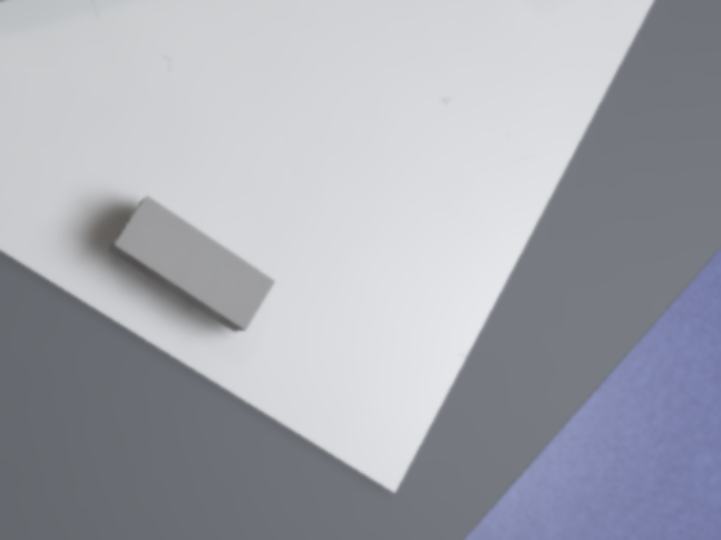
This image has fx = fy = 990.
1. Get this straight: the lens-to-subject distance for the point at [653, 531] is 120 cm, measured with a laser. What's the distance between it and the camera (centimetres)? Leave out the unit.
120
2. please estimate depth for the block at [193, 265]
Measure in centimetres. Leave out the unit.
35.4
